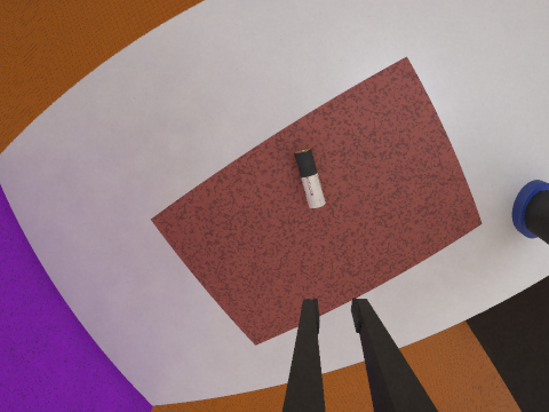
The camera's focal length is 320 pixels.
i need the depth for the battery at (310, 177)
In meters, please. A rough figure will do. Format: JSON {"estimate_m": 0.37}
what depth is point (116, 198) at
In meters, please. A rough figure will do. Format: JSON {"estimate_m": 0.42}
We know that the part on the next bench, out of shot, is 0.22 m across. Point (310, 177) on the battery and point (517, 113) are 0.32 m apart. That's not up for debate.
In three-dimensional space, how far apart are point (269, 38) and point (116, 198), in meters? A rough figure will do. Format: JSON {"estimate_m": 0.31}
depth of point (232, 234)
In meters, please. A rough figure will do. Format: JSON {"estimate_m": 0.44}
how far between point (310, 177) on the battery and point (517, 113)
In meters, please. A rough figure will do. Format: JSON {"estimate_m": 0.32}
